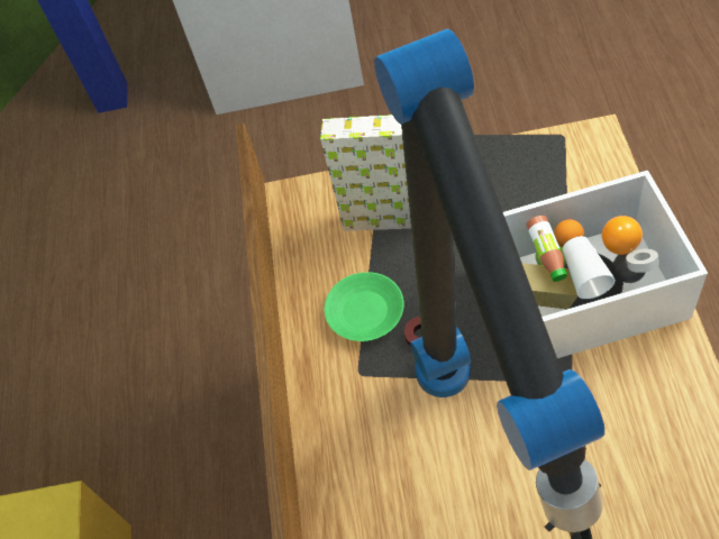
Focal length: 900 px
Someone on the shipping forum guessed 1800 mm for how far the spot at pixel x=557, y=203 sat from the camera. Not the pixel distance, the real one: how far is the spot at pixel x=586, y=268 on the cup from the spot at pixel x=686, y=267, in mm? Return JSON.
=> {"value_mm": 201}
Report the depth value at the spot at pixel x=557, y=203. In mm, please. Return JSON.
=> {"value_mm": 1816}
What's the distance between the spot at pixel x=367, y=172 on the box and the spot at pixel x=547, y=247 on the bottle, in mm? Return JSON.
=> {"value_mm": 397}
